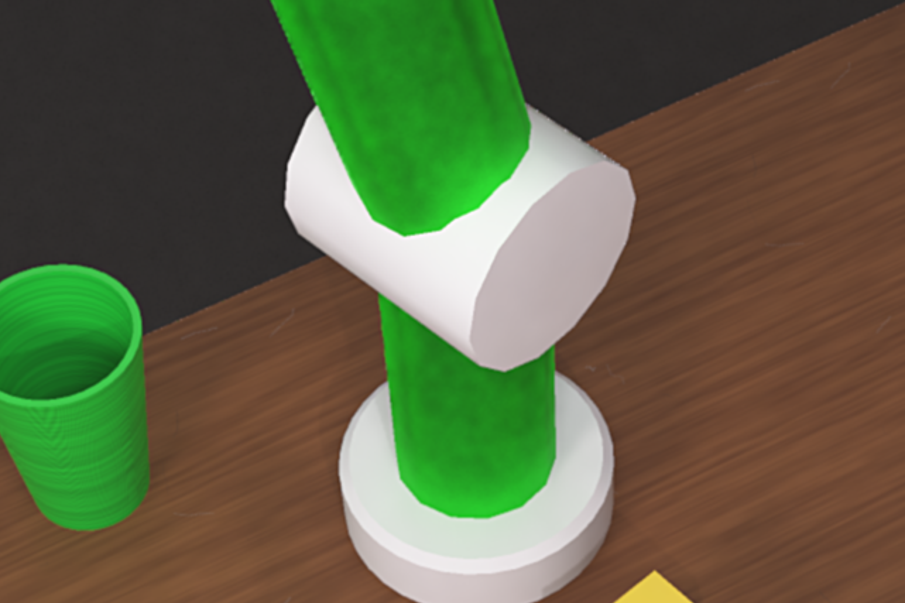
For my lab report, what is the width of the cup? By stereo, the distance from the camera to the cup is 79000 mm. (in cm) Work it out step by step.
79000 mm can't be right, so I'll go by the picture.
Distance ≈ 96.9 cm
Endpoints: (1, 431), (143, 360)
Size in pixels = √((143 − 1)² + (431 − 360)²) = 159 px
Focal length ≈ 2590 px
True size = distance × size in pixels ÷ focal length = 96.9 × 159 ÷ 2590 = 5.9 cm
